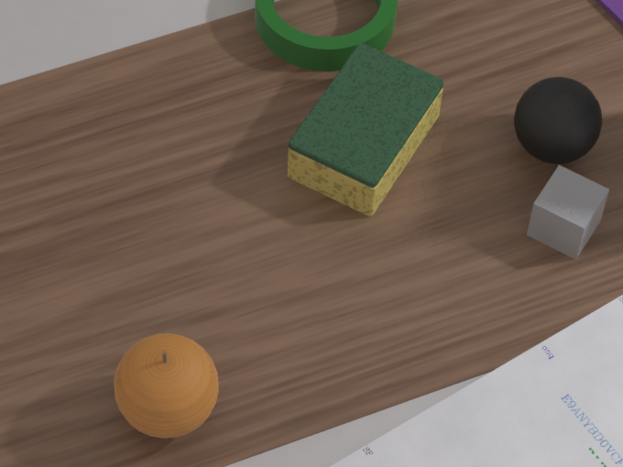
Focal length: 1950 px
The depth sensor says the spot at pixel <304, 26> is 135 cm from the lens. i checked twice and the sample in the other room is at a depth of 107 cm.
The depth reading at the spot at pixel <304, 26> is 135 cm.
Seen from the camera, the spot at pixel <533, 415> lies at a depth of 119 cm.
